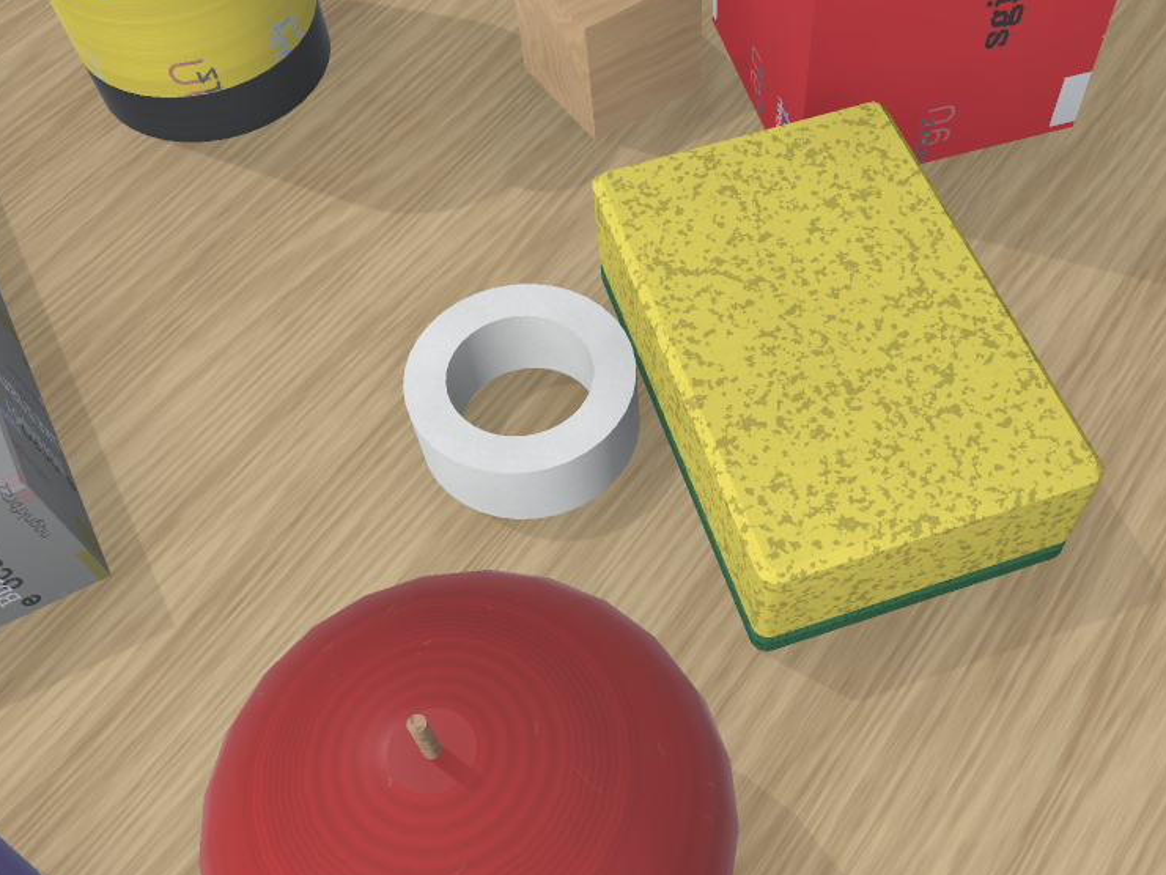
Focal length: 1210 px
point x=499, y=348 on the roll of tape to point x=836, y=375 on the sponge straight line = 81 mm
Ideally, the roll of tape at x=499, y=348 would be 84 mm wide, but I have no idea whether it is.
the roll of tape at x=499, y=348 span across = 49 mm
